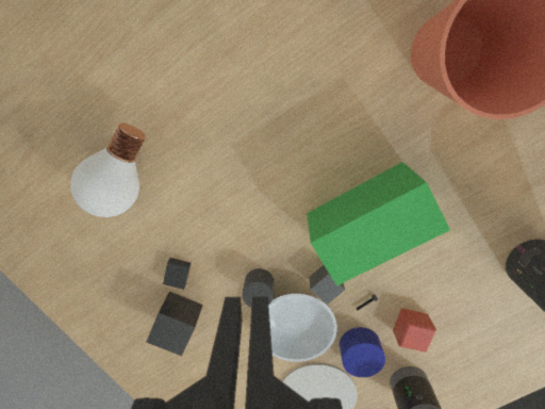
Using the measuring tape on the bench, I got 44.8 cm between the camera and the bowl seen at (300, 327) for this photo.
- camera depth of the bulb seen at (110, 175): 34.7 cm
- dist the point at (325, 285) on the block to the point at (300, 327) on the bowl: 7.3 cm
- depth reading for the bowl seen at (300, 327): 44.8 cm
